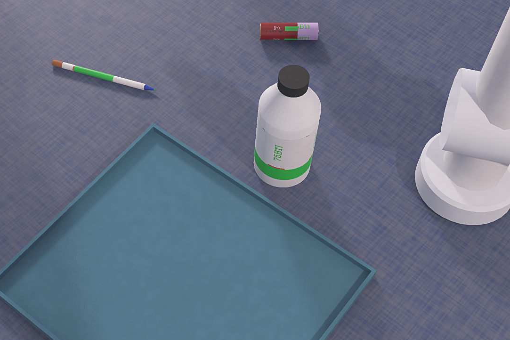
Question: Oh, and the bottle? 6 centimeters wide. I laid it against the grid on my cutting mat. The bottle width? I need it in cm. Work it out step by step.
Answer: Actual span ~ 6.0 cm (given)
There's nothing to calculate: the width is 6.0 cm.
